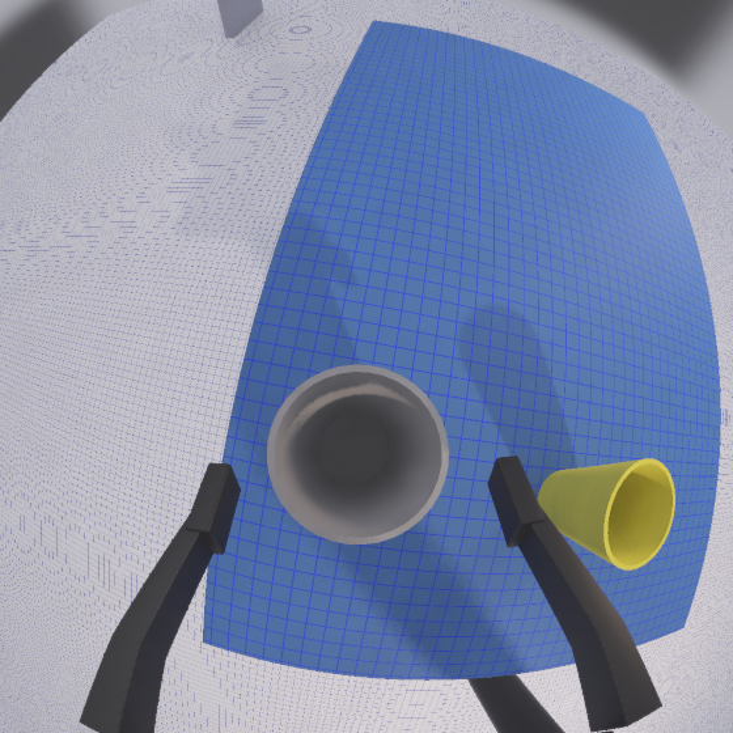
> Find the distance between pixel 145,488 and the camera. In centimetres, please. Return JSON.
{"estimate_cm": 102.5}
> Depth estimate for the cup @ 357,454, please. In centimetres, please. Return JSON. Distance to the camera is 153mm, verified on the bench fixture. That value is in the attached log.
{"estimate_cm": 15.3}
